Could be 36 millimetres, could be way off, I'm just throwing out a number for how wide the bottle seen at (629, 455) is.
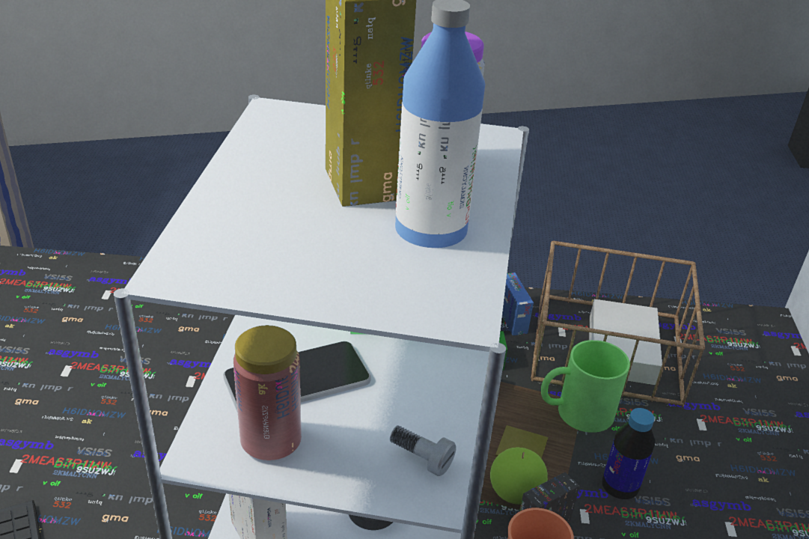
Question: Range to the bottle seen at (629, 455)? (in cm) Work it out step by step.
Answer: Physical size: about 4.9 cm
Opposite edges: (612, 447), (649, 459)
Size in the image = sqrt((649 - 612)^2 + (459 - 447)^2) = 39 px
Focal length: about 890 px
Distance = focal length * physical size / size in the image = 890 * 4.9 / 39 = 111.8 cm
